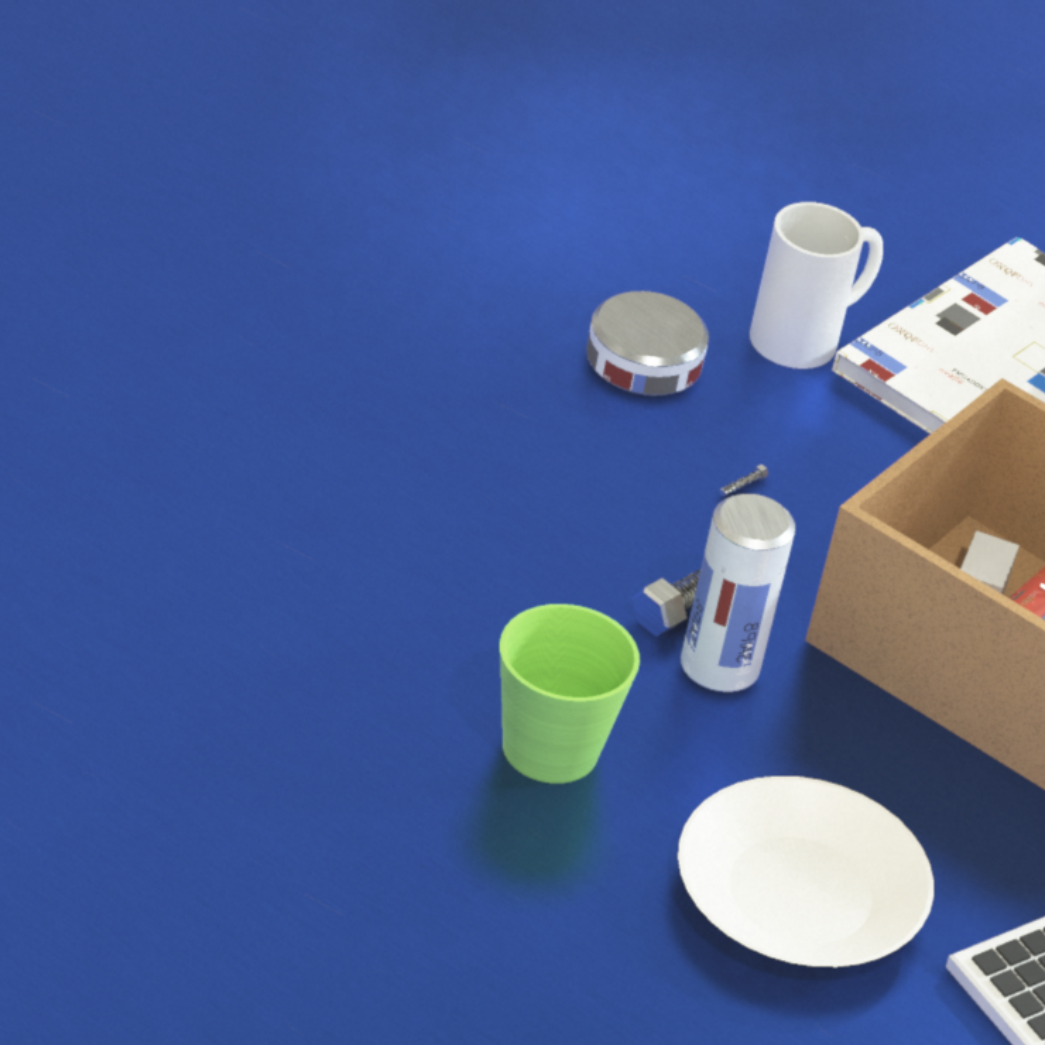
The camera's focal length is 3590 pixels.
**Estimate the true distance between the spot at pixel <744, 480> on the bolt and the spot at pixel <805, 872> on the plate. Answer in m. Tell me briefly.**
approx 0.37 meters

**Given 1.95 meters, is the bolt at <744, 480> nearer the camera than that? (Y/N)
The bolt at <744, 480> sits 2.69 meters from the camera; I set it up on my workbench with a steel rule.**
N

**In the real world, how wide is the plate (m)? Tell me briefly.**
0.17 meters

